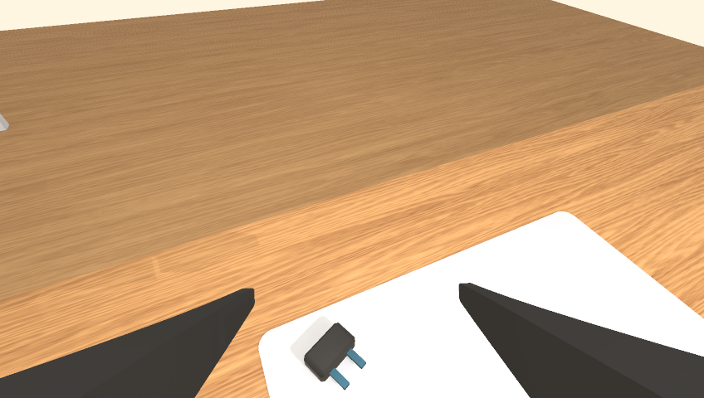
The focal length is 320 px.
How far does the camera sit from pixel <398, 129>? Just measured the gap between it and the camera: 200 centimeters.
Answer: 200 centimeters.
